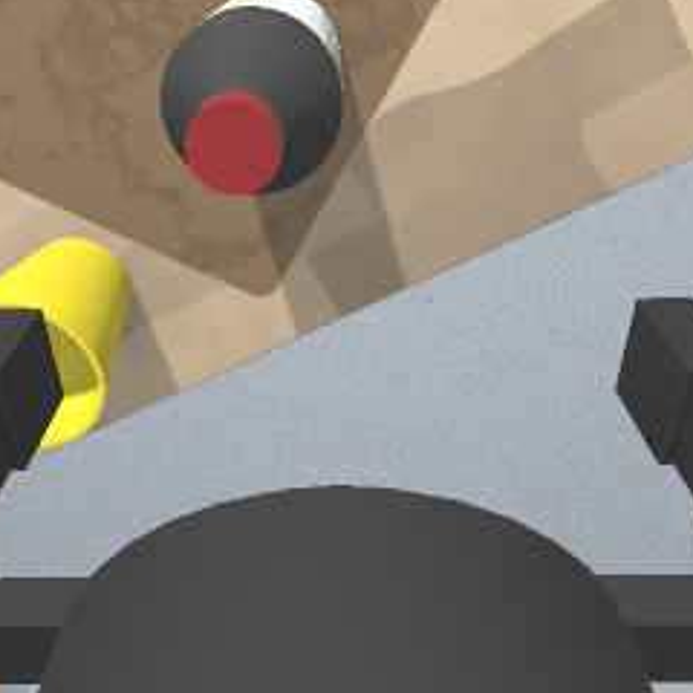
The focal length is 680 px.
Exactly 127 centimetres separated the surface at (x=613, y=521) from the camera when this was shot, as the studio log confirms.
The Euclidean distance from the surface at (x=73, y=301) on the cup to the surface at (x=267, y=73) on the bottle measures 15 centimetres.
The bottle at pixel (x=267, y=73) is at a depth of 19 centimetres.
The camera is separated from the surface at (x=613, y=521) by 127 centimetres.
